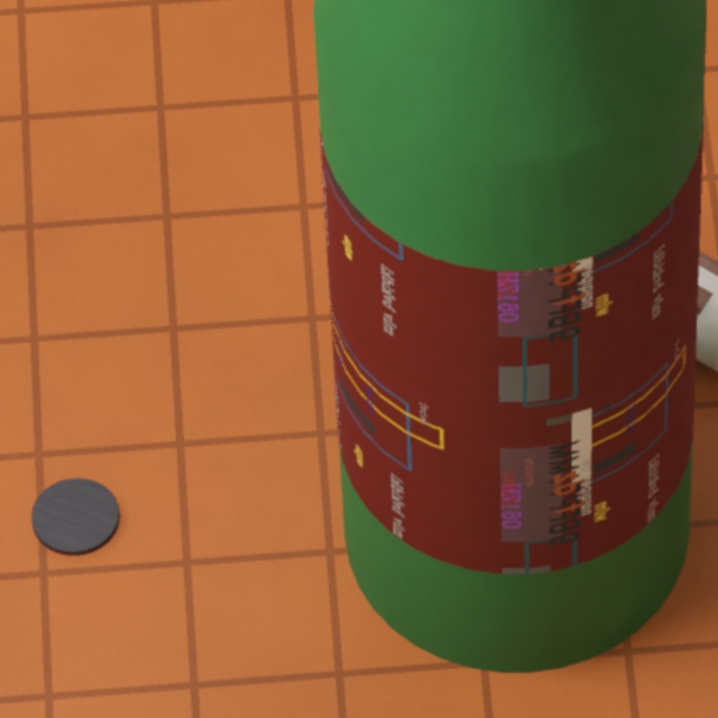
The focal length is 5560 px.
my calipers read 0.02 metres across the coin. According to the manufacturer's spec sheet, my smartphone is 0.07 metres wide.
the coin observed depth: 1.28 metres.
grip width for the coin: 0.02 metres.
